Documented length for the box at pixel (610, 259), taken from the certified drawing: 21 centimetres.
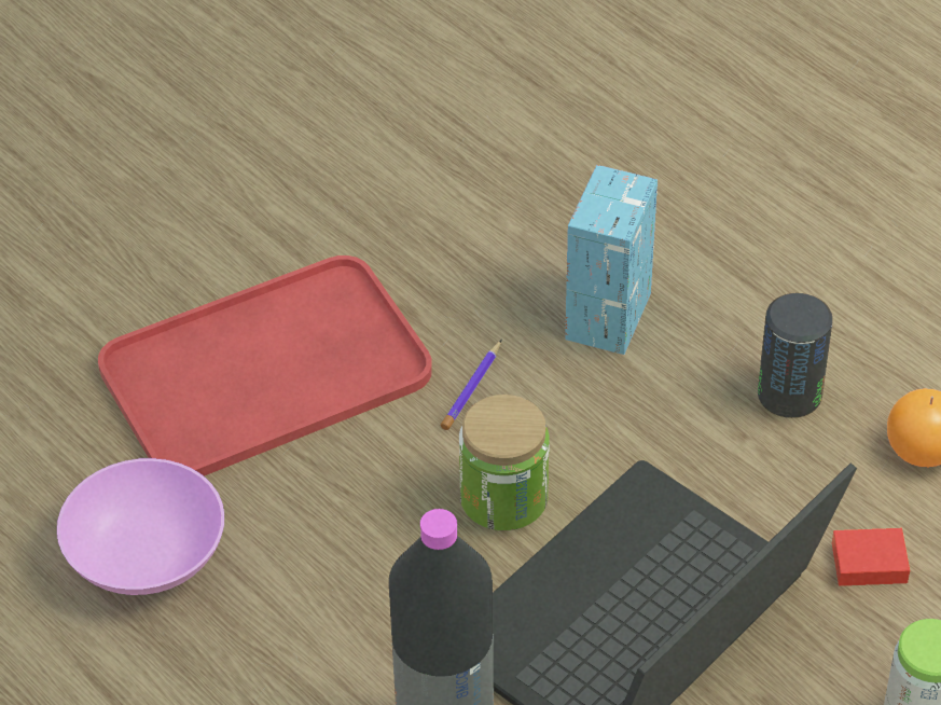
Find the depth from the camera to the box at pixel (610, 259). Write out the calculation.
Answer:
Actual size: about 21.0 cm (as stated)
Opposite edges: (604, 348), (614, 170)
Size in the image = sqrt((614 - 604)^2 + (348 - 170)^2) = 178 px
Focal length: about 2610 px
Depth = focal length * actual size / size in the image = 2610 * 21.0 / 178 = 307.9 cm
